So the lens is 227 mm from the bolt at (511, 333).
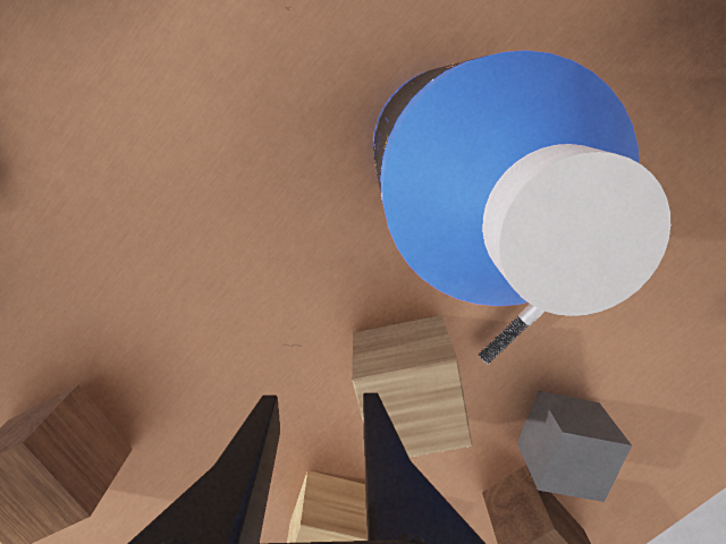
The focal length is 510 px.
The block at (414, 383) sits 200 mm from the camera.
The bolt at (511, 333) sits 227 mm from the camera.
